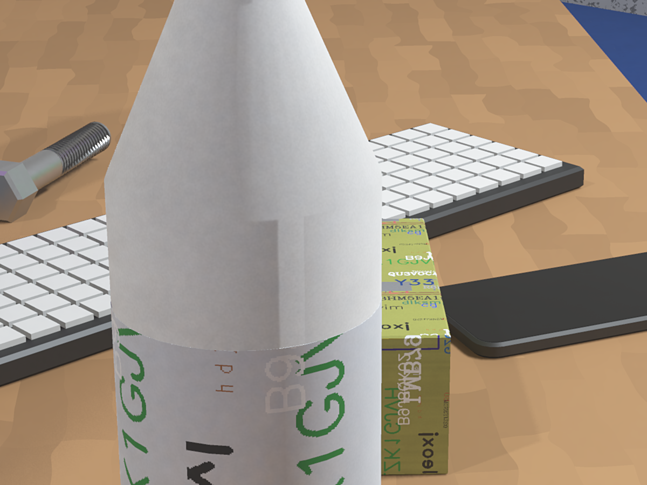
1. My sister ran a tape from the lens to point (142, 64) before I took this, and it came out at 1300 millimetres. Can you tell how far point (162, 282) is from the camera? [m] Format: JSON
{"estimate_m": 0.438}
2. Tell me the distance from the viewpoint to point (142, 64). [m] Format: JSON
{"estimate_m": 1.3}
